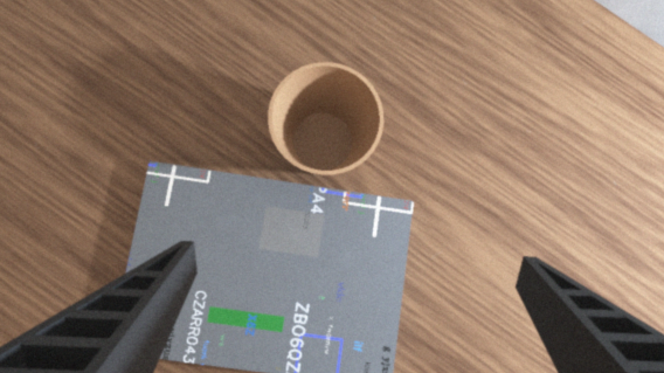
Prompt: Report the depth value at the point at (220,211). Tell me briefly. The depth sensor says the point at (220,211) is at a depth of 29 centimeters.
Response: 29 centimeters from the camera.

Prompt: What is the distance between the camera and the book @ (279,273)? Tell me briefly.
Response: 29 centimeters.

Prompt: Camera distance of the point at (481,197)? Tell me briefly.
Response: Depth: 31 centimeters.

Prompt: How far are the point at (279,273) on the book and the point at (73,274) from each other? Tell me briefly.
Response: I get 14 centimeters.

